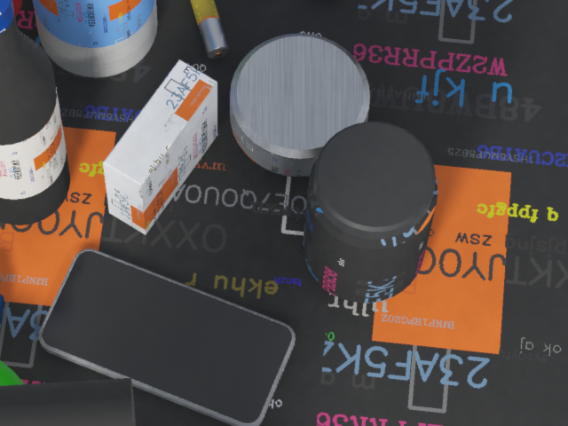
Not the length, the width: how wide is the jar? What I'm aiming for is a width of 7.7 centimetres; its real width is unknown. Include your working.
Depth ≈ 117.9 cm
Opposite edges: (307, 206), (432, 218)
Apparent size = √((432 − 307)² + (218 − 206)²) = 126 px
Focal length ≈ 2100 px
Real size = depth × apparent size ÷ focal length = 117.9 × 126 ÷ 2100 = 7.1 cm
